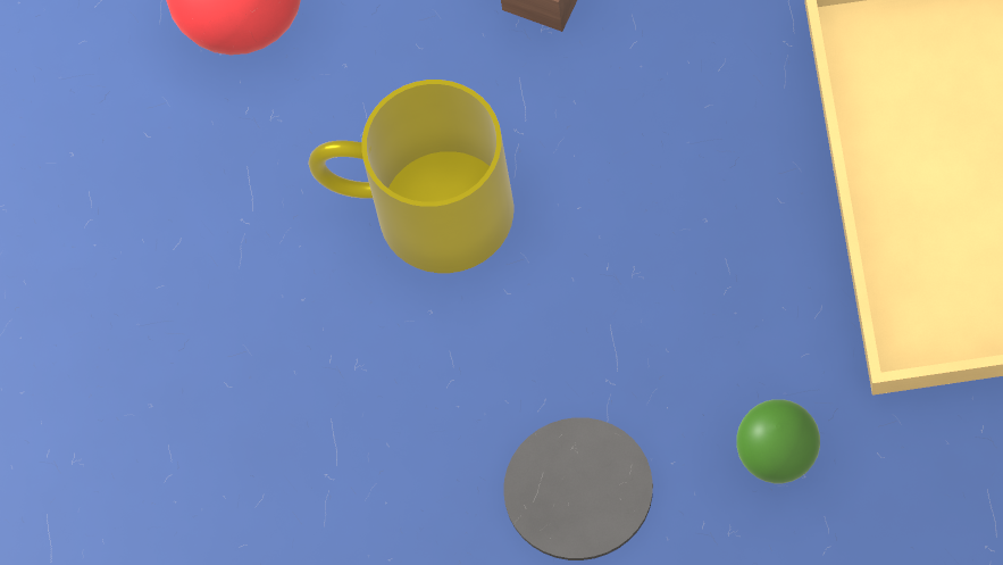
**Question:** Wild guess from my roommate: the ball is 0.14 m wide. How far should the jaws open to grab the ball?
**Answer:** around 0.05 m

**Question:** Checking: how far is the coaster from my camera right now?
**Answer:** around 2.41 m

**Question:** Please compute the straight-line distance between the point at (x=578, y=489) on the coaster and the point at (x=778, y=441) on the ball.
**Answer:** around 0.13 m

